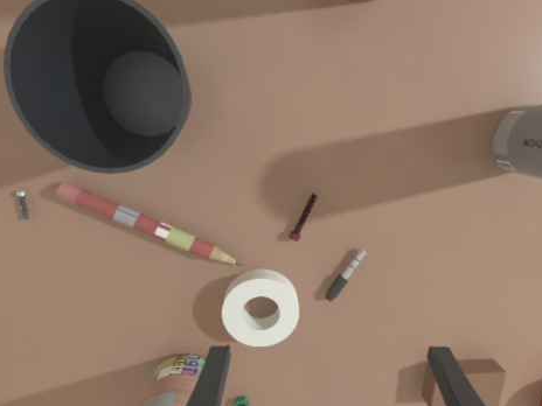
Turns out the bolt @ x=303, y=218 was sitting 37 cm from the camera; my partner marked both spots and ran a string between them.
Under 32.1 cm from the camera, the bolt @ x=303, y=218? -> no
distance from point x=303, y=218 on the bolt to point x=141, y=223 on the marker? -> around 16.2 cm
